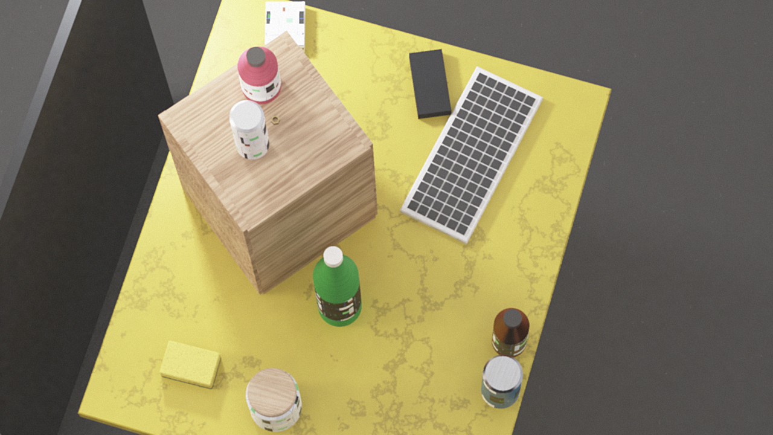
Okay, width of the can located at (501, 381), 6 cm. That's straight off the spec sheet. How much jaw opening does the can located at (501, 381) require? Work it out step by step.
True span = 6.0 cm (from the question)
Answer: 6.0 cm
